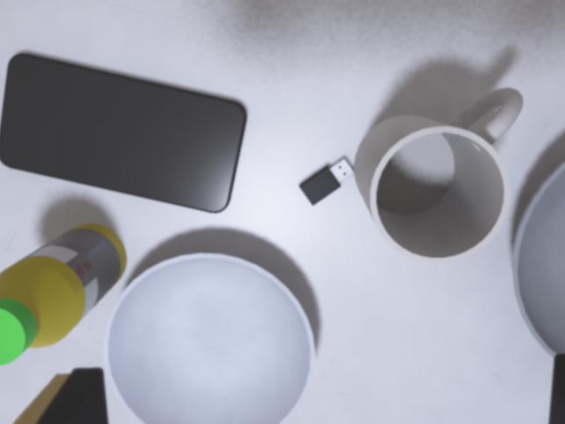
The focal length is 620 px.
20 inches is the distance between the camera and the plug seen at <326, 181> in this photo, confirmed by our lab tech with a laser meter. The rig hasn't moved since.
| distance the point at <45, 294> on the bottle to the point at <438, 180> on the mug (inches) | 12.4 |
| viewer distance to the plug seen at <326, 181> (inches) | 20 |
